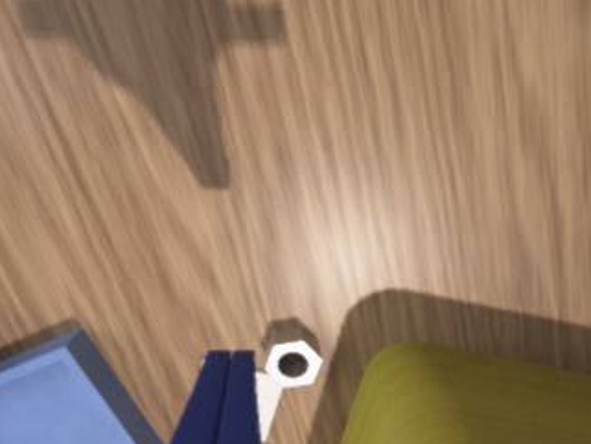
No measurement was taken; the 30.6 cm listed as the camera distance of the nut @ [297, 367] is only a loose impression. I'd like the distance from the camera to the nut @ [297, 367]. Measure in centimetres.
19.4
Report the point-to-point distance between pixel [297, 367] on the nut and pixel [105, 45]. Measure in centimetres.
17.9
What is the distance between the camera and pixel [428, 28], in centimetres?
15.2
